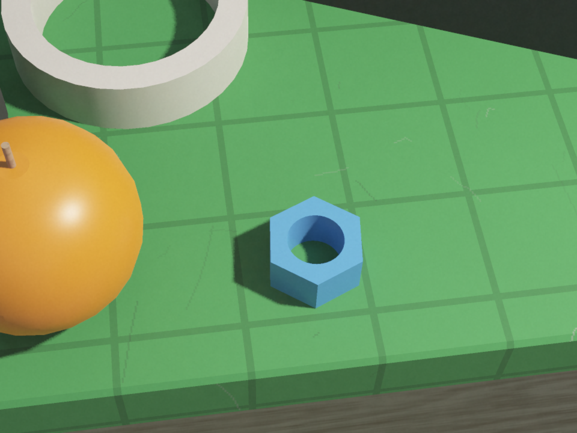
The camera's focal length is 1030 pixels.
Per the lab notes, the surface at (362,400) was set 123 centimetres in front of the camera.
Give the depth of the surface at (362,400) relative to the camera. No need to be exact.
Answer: 123 centimetres
